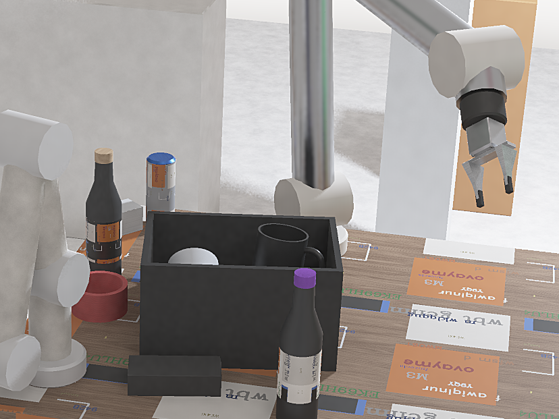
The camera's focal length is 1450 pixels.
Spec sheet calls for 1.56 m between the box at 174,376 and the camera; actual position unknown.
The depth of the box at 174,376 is 2.11 m.
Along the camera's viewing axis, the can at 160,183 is 2.62 m out.
